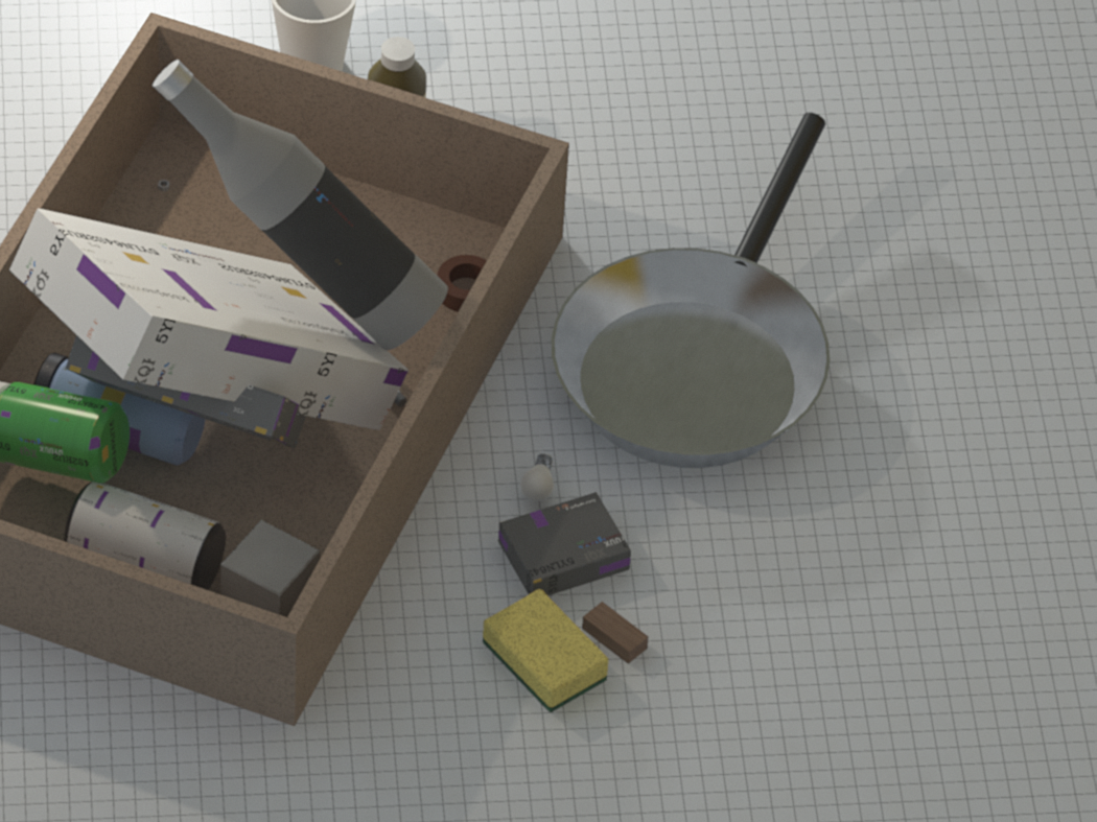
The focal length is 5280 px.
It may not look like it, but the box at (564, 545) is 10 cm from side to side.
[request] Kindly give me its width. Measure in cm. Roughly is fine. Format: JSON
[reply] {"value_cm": 10}
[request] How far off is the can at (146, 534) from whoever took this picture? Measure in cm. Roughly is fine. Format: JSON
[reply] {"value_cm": 452}
